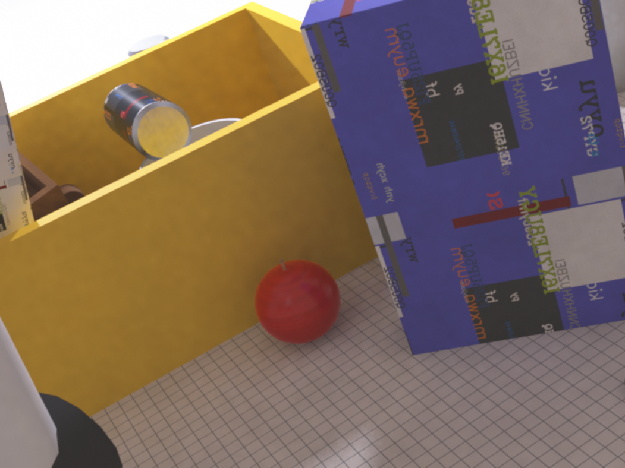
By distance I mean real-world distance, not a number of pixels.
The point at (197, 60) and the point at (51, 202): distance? 10.3 in
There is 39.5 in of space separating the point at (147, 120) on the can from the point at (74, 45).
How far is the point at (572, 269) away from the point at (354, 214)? 9.1 in
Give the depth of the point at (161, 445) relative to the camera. 31.1 in
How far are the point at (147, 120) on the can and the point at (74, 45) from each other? 39.5 in
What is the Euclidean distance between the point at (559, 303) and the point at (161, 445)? 12.5 in
